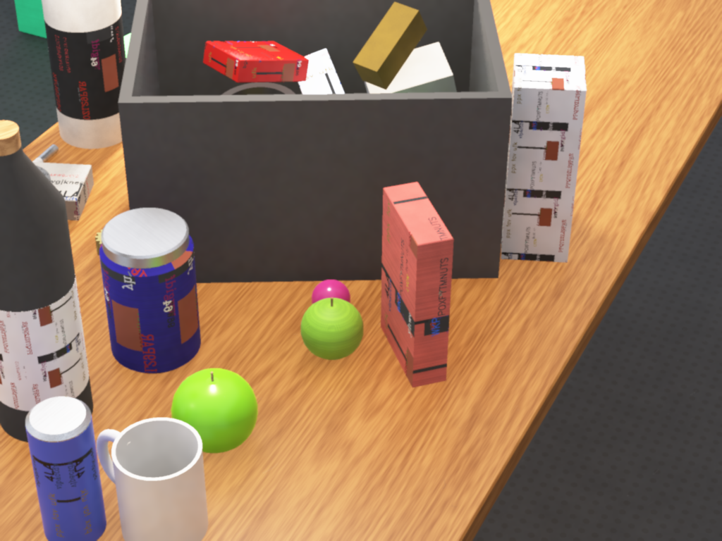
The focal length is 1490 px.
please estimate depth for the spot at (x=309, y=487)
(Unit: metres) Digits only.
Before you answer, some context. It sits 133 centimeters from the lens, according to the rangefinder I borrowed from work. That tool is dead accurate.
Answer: 1.33
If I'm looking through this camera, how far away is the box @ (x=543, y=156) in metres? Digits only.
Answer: 1.52
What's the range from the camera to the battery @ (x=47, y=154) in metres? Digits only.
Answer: 1.75
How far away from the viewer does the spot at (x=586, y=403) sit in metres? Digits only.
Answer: 2.42
